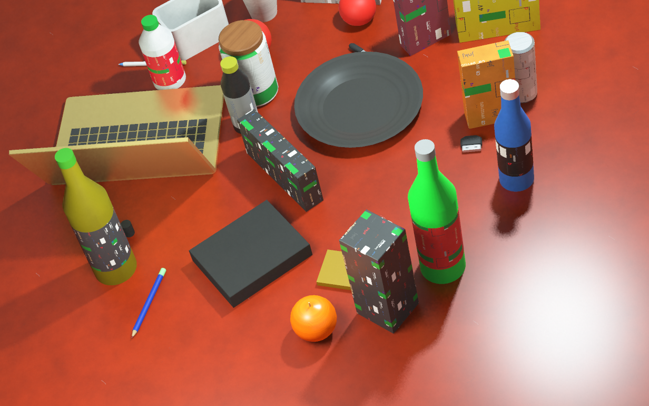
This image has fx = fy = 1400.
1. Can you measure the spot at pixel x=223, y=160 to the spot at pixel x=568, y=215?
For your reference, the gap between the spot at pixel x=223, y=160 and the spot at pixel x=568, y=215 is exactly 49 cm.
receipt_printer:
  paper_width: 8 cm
49 cm
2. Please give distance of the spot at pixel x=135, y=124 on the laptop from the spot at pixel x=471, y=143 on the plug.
49 cm
